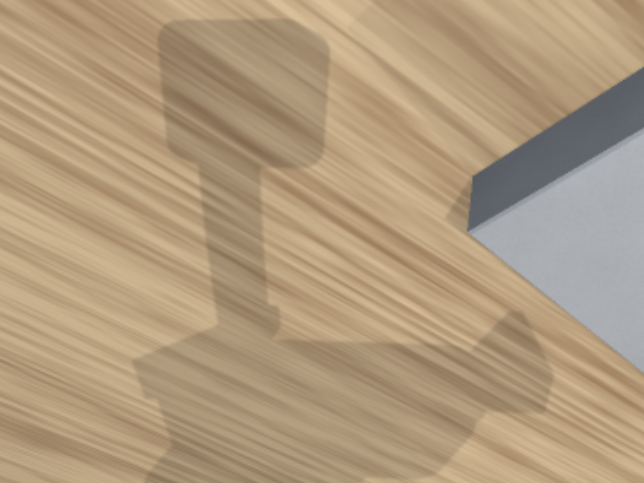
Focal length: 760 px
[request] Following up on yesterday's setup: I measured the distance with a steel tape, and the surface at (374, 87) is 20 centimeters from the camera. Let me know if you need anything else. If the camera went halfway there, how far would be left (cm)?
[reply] It works out to 10 centimeters.
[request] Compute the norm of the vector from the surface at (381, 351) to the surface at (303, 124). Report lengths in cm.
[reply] 10.7 centimeters
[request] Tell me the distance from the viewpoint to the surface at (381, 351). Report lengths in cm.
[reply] 28.8 centimeters.
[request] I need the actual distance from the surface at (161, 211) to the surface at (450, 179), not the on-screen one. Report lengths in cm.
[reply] 9.5 centimeters
